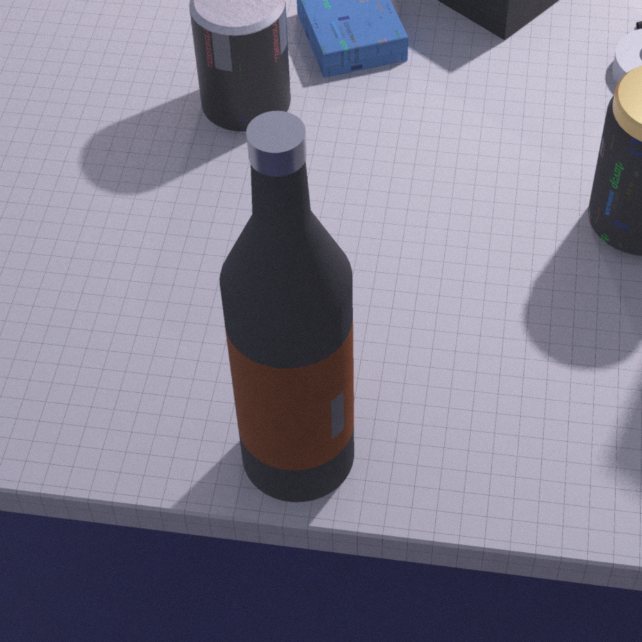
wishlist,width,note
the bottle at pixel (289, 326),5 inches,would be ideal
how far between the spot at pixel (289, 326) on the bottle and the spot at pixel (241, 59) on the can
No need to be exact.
About 14 inches.
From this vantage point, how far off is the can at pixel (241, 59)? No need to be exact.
About 42 inches.
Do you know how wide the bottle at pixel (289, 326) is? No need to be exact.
About 3 inches.
